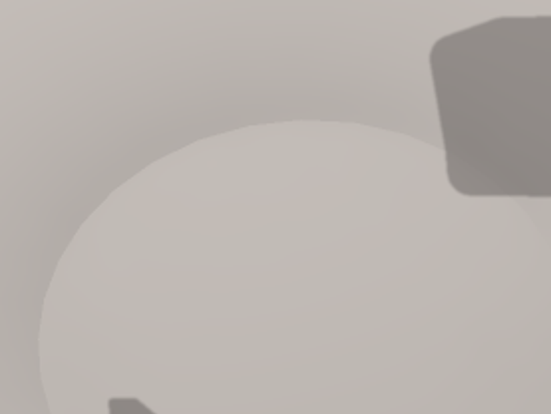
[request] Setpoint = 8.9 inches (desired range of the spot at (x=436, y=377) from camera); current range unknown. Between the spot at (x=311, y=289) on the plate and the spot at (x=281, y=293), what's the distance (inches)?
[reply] approx. 0.2 inches
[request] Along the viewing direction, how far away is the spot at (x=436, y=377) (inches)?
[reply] approx. 7.3 inches
